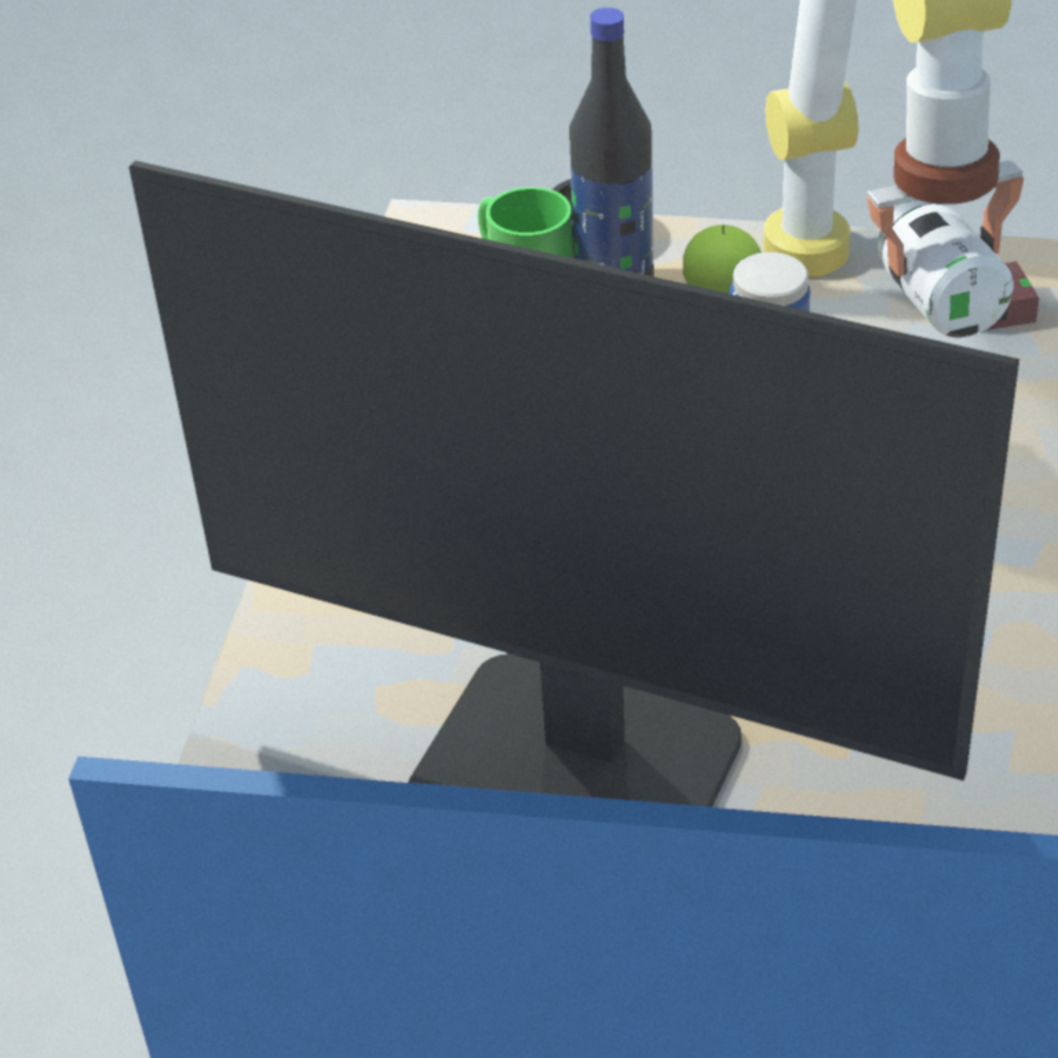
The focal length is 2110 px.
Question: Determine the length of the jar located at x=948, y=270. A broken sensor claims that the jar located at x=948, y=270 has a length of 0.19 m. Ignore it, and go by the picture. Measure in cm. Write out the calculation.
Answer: Distance: about 173.2 cm
Edges: (894, 215), (994, 321)
Size in the image = sqrt((994 - 894)^2 + (321 - 215)^2) = 146 px
Physical size = distance * size in the image / focal length = 173.2 * 146 / 2110 = 12.0 cm
